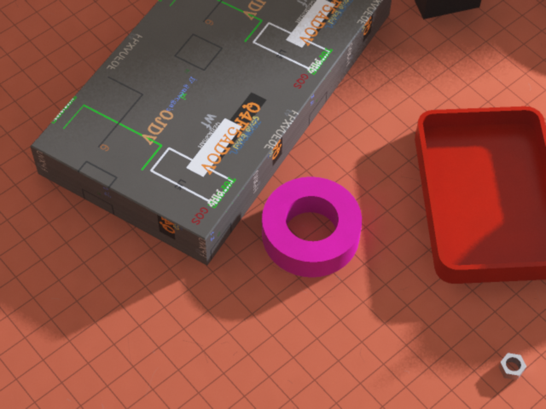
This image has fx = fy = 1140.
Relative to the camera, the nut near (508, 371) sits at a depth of 644 millimeters.
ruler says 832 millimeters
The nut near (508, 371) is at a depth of 832 millimeters.
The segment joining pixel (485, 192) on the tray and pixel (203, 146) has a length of 231 millimeters.
